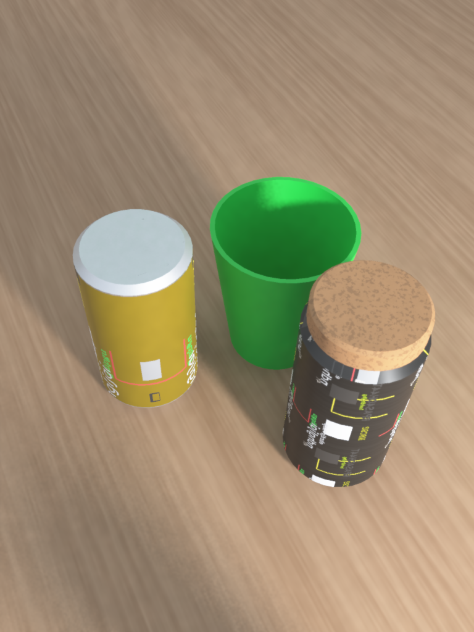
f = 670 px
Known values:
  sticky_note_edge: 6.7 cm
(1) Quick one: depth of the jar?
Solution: The range from the camera to the jar is 31.9 cm.
